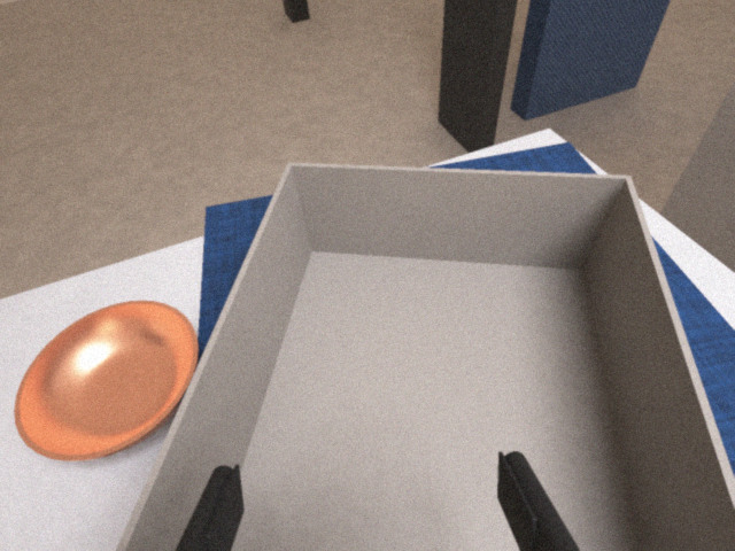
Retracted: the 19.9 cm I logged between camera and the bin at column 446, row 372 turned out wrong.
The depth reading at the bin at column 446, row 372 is 27 cm.
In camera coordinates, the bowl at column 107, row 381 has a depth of 28.1 cm.
